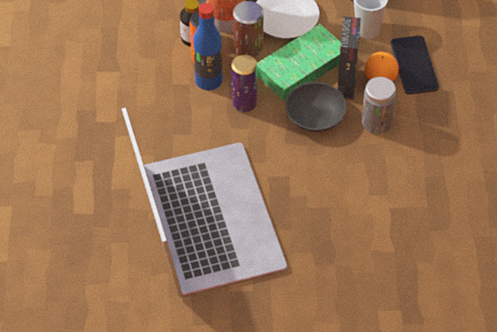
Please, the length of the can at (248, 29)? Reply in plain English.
Somewhere around 0.12 m.
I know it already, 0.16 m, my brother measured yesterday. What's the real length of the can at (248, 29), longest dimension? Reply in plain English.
0.16 m end to end.
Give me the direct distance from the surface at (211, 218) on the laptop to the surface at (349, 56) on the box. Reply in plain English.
0.58 m
